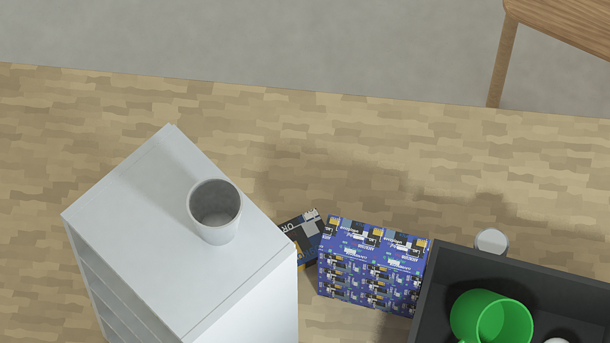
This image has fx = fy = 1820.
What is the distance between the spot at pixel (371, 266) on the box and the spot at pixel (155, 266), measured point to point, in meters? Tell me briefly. roughly 0.46 m
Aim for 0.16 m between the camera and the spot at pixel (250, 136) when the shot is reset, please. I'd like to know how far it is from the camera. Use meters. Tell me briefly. 2.98 m, roughly.
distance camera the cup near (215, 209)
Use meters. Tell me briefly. The depth is 2.35 m.
